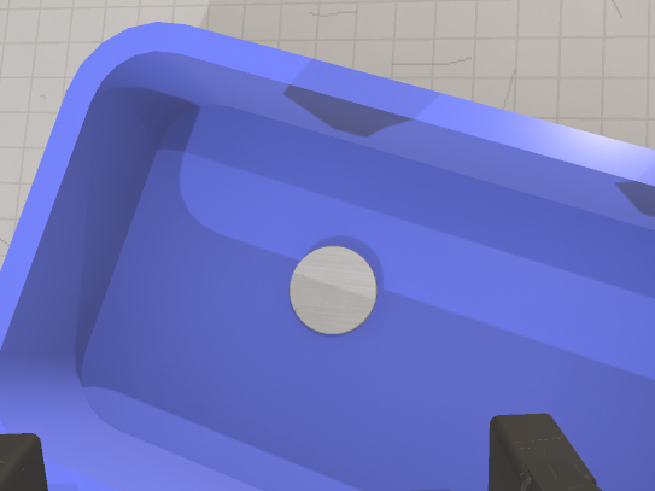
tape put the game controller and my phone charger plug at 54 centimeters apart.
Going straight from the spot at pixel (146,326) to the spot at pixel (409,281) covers 6.8 centimeters.
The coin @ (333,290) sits 16.7 centimeters from the camera.
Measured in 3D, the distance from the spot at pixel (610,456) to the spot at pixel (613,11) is 10.5 centimeters.
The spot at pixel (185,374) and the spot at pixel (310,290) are 3.9 centimeters apart.
